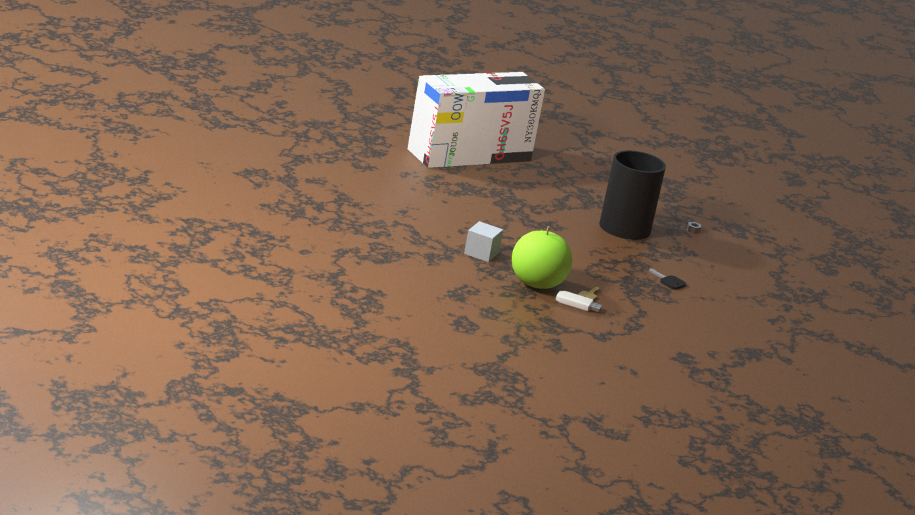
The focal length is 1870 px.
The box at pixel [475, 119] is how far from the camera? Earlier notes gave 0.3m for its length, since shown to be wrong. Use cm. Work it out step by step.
True span ≈ 17.2 cm
Edges: (412, 122), (539, 117)
Span in the image = sqrt((539 - 412)^2 + (122 - 117)^2) = 127 px
Depth = focal length * true span / span in the image = 1870 * 17.2 / 127 = 253.3 cm
